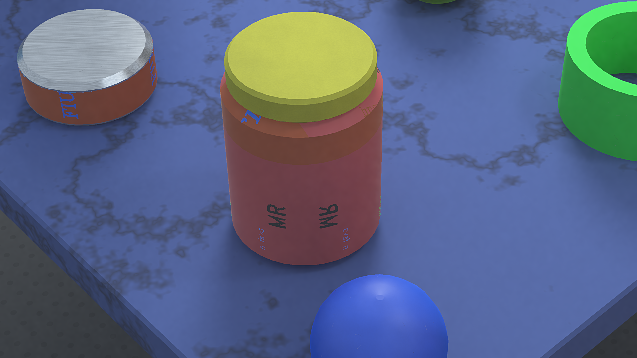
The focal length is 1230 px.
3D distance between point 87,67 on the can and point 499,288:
29cm
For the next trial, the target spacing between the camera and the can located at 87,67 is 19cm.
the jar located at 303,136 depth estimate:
61cm
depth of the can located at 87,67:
76cm
